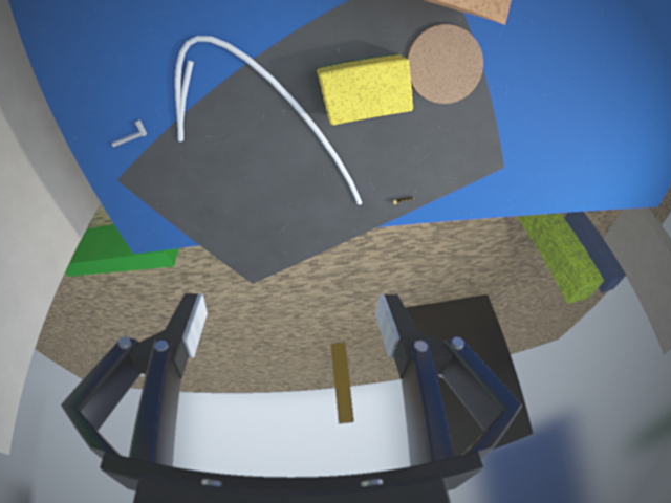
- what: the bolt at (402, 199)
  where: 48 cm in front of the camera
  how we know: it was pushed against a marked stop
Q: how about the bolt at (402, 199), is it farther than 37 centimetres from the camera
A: yes
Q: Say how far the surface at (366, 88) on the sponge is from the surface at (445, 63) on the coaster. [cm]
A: 11.6 centimetres
